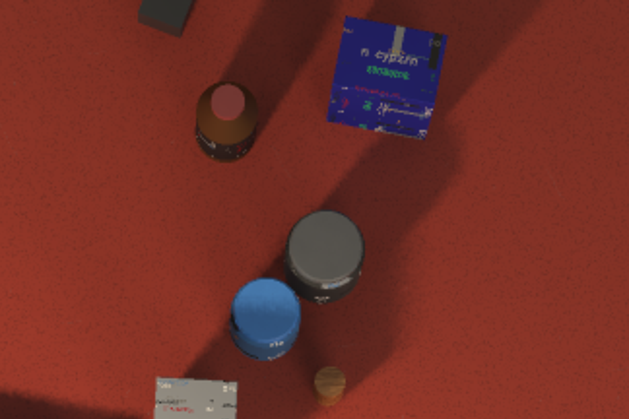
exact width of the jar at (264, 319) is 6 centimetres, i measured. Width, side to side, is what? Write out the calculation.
Physical span = 6.0 cm (given)
So the width is 6.0 cm.
